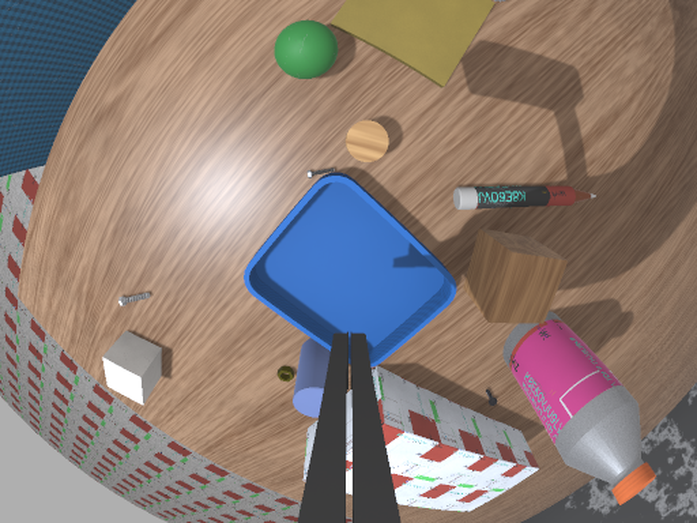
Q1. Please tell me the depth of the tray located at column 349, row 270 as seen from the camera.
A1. 21.3 centimetres

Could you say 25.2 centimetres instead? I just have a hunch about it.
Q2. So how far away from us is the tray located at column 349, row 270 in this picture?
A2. 21.3 centimetres

